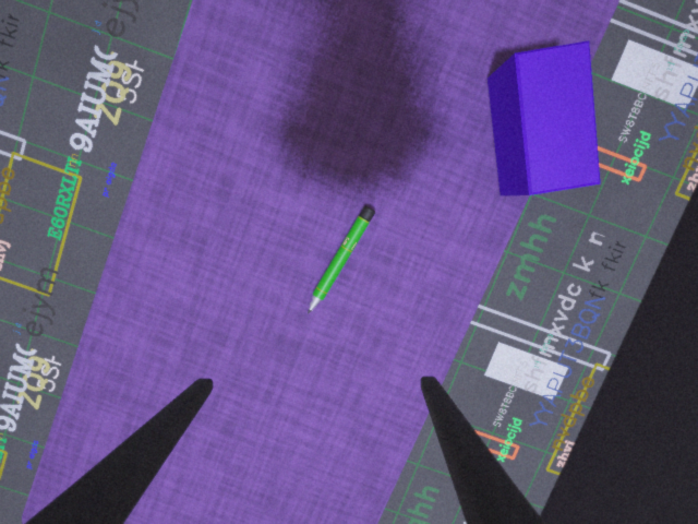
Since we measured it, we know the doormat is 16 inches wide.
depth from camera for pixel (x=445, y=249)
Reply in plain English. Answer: The z-distance from the camera to pixel (x=445, y=249) is 11.9 inches.
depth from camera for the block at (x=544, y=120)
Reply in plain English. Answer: Seen from the camera, the block at (x=544, y=120) lies at a depth of 9.5 inches.
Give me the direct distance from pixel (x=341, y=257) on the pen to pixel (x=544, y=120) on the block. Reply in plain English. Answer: A straight line from pixel (x=341, y=257) on the pen to pixel (x=544, y=120) on the block would be 5.8 inches long.
